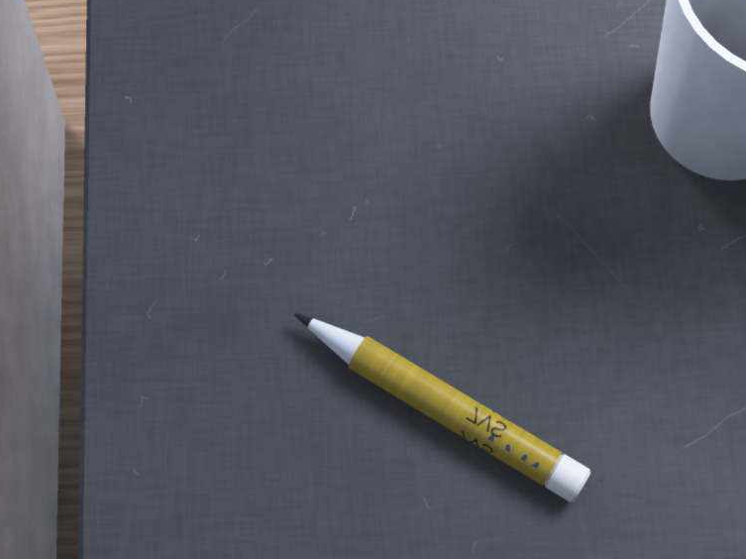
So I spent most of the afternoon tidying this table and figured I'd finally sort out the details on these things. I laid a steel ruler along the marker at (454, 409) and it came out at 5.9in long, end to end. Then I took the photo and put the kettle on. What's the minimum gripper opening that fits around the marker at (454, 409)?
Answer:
about 0.6in
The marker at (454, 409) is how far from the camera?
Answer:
about 27.7in
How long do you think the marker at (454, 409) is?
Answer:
5.9in
